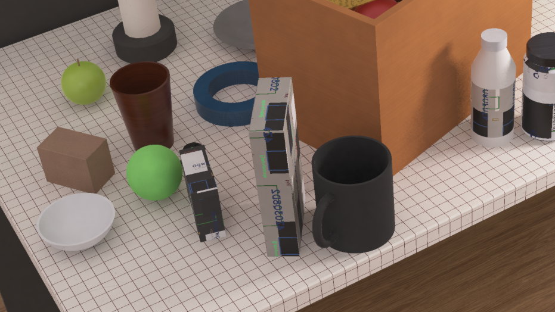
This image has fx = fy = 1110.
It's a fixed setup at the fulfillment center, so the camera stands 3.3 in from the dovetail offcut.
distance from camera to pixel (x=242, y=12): 64.2 in
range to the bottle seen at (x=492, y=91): 50.8 in
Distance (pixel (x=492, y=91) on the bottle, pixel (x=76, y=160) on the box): 19.7 in
